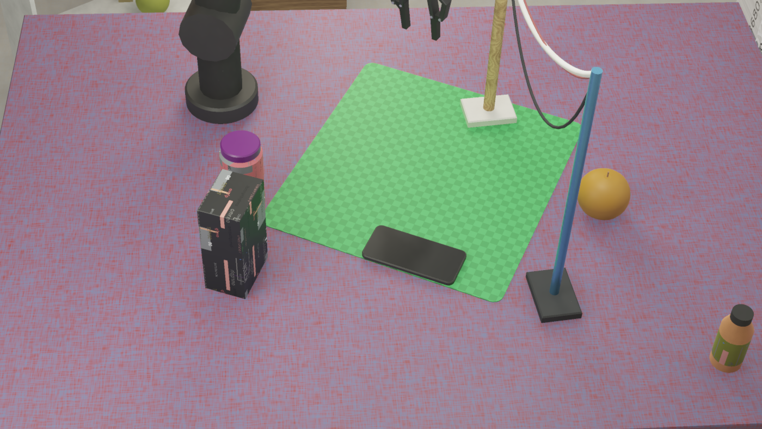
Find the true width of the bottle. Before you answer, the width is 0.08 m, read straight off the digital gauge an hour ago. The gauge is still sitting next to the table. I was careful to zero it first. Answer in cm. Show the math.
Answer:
Actual size ≈ 8.0 cm, as given
So the width is 8.0 cm.
